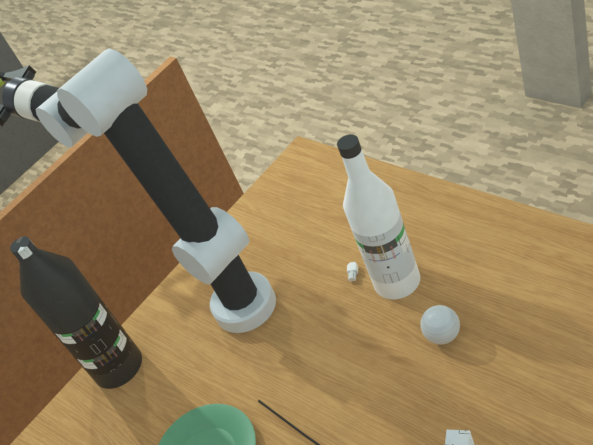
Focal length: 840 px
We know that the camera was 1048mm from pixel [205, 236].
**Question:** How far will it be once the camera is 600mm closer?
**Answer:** It works out to 448mm.

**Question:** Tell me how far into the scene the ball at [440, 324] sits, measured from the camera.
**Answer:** 1005mm from the camera.

